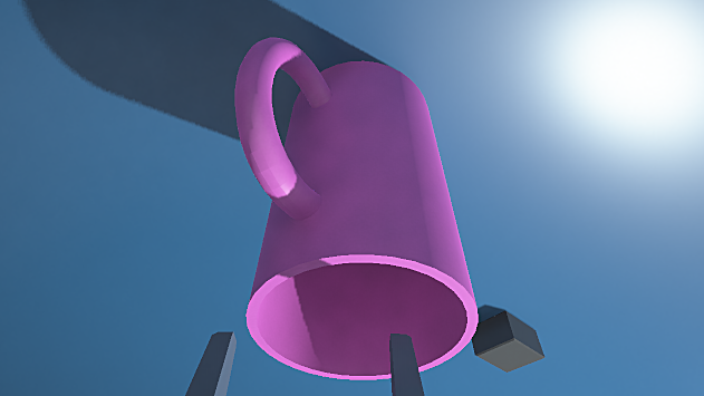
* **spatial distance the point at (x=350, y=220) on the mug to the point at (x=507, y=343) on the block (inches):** 9
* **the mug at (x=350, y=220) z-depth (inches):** 4
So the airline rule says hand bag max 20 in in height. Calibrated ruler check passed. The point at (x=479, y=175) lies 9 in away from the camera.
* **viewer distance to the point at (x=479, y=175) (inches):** 9
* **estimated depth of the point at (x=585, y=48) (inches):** 7
